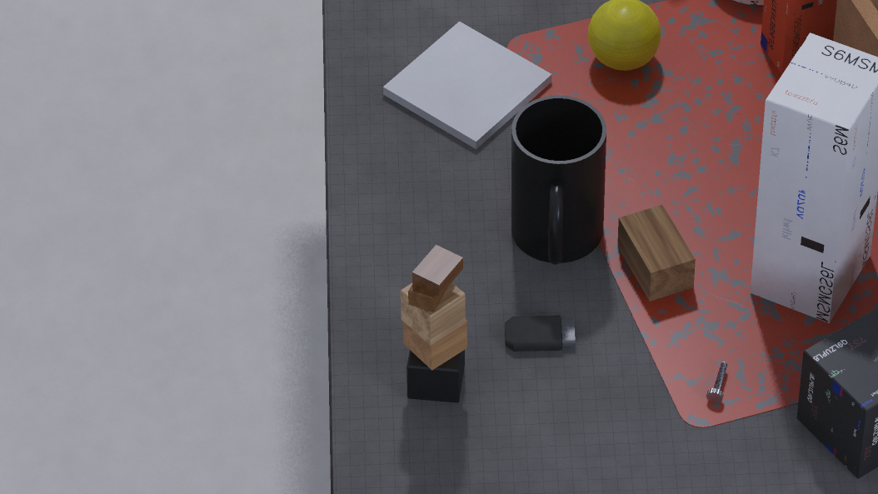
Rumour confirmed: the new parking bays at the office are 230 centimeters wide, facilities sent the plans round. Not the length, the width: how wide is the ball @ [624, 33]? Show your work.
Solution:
Depth ≈ 273.4 cm
Edges: (592, 49), (657, 17)
Size in pixels = √((657 − 592)² + (49 − 17)²) = 72 px
Focal length ≈ 3550 px
Physical size = depth × size in pixels / focal length = 273.4 × 72 / 3550 = 5.5 cm
